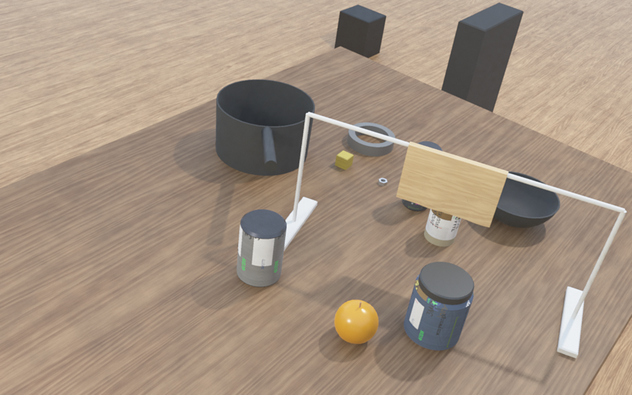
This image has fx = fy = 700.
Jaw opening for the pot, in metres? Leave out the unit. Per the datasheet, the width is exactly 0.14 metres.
0.14

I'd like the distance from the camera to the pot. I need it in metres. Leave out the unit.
1.21

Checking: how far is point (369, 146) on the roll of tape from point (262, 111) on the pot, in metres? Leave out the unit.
0.2

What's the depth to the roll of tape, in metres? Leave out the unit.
1.18

